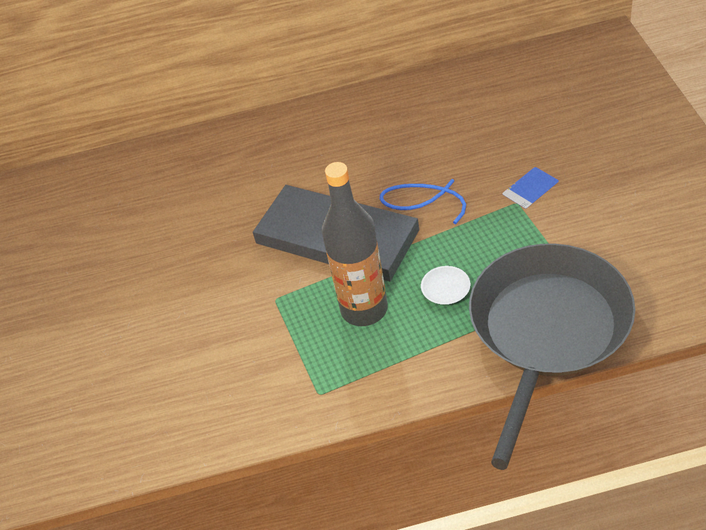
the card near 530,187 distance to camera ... 1.64 metres
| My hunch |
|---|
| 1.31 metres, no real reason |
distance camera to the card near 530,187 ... 1.64 metres
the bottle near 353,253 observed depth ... 1.36 metres
